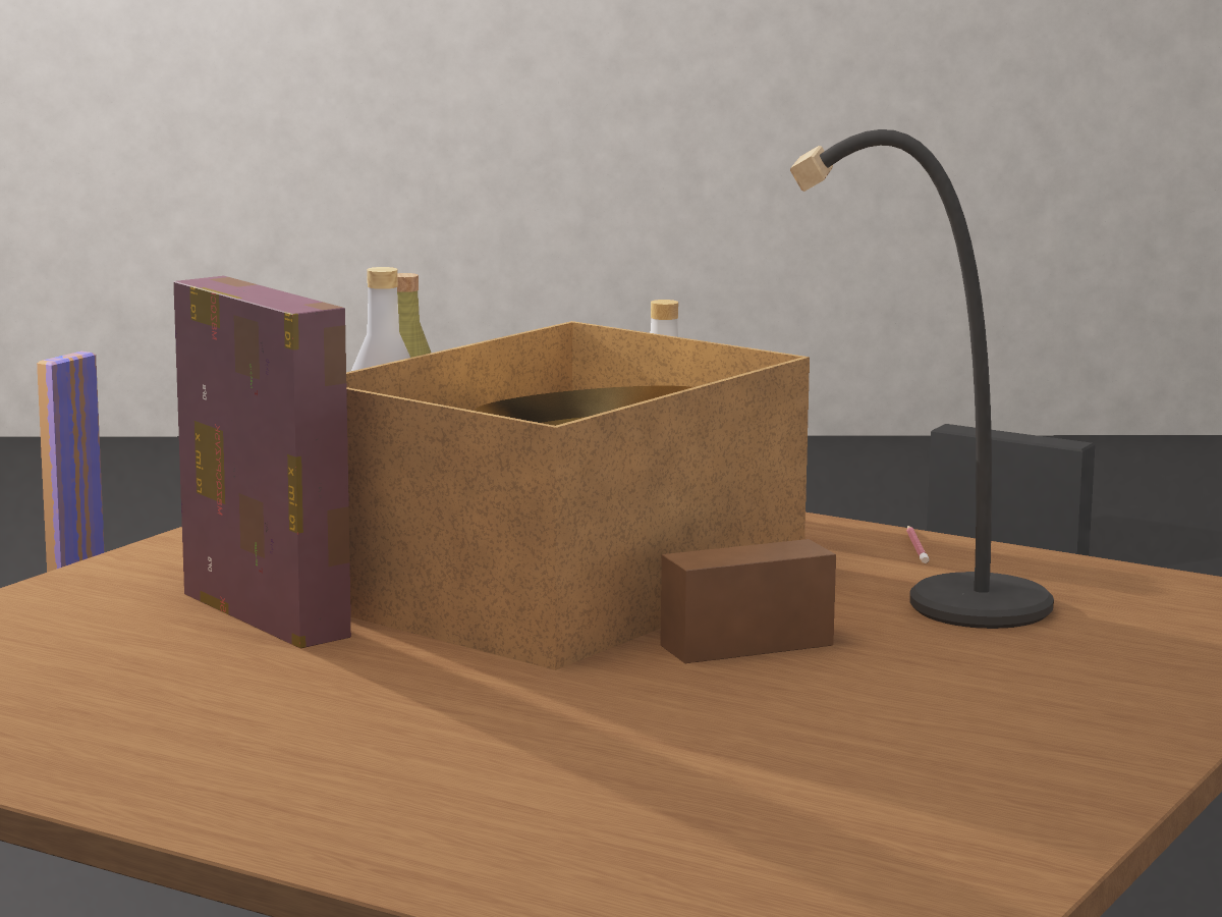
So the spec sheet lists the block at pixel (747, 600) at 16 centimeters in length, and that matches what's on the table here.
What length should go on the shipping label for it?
It's 16 centimeters long.
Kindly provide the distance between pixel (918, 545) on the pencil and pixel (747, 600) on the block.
It comes to 40 centimeters.
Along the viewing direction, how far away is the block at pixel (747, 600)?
The depth is 221 centimeters.
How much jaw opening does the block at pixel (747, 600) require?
10 centimeters wide.
